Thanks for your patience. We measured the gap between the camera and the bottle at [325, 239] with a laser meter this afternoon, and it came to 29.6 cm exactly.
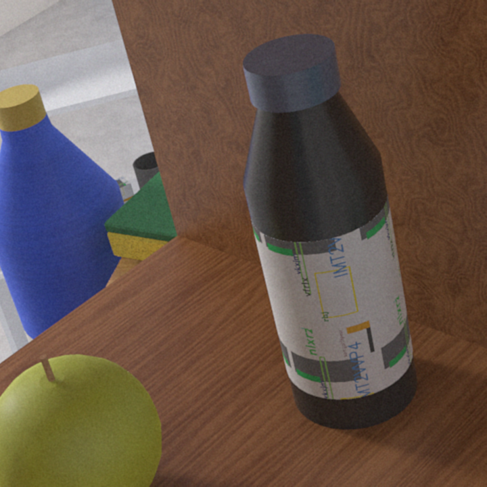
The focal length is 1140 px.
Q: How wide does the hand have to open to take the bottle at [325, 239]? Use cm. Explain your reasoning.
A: Distance ~ 29.6 cm, as given
Opposite edges: (258, 247), (391, 217)
Apparent size = sqrt((391 - 258)**2 + (247 - 217)**2) = 136 px
Real size = distance * apparent size / focal length = 29.6 * 136 / 1140 = 3.5 cm
